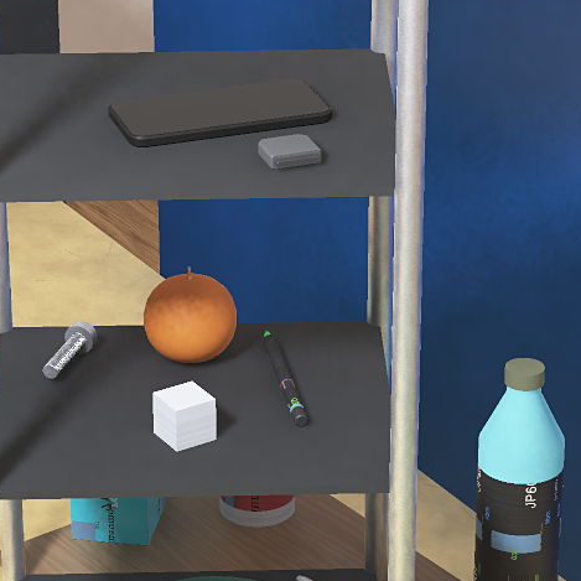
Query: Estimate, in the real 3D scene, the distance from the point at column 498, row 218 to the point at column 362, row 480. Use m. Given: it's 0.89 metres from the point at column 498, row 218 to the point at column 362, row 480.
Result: 0.89 metres
